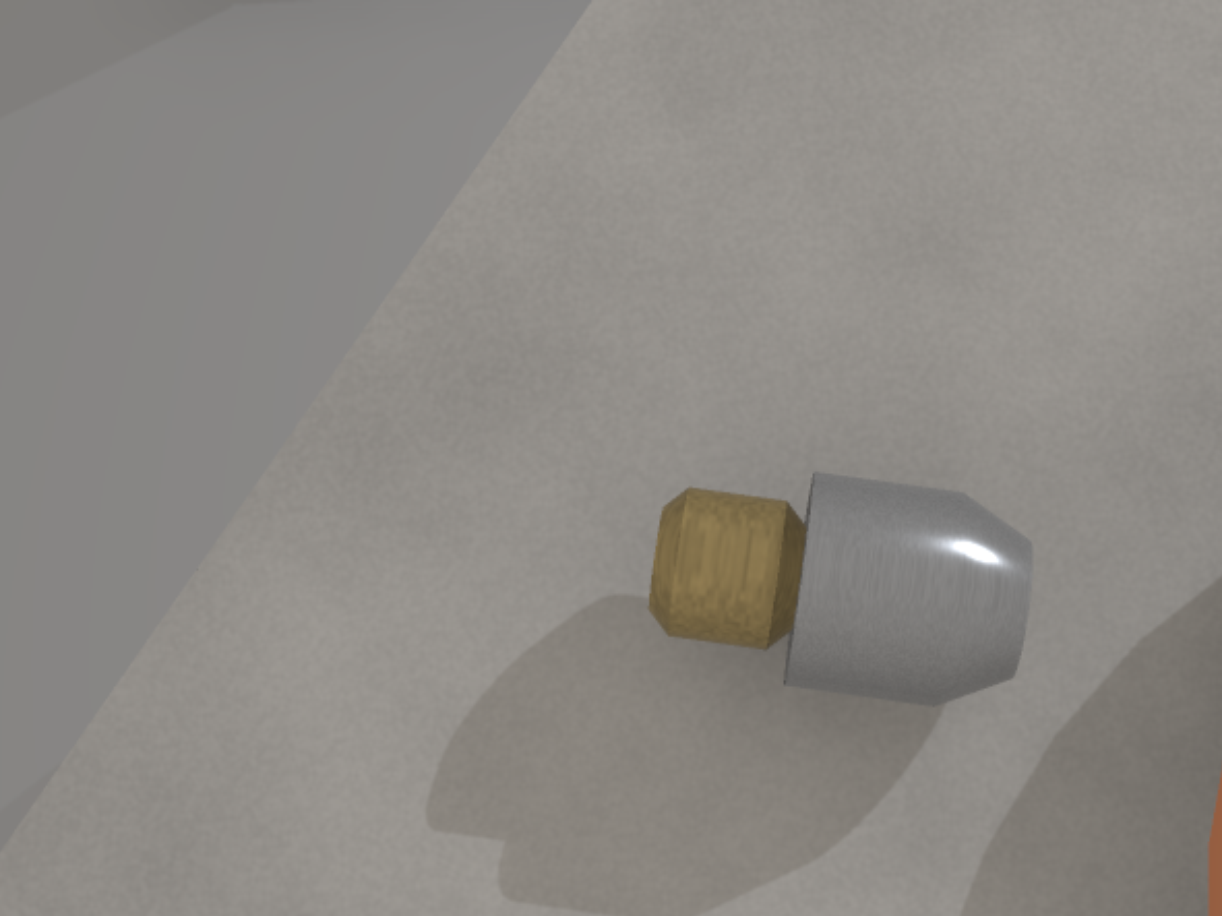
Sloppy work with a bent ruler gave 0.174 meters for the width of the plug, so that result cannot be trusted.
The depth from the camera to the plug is 0.204 meters.
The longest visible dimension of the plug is 0.036 meters.
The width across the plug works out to 0.02 meters.
